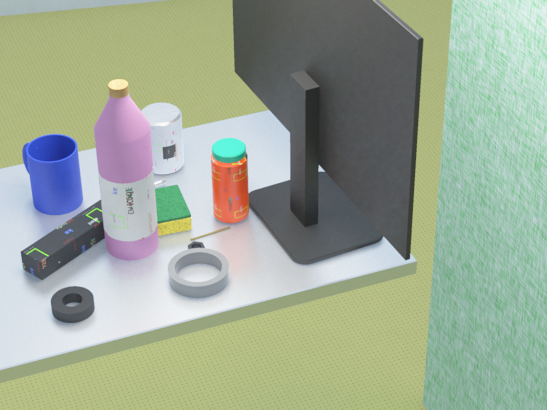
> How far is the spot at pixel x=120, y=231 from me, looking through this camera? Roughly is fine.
2.3 m
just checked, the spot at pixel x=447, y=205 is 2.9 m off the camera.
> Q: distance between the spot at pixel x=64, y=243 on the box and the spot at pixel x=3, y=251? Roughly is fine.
0.1 m
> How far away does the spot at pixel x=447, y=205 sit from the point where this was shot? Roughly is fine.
2.9 m
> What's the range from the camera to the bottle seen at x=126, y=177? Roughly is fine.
2.2 m
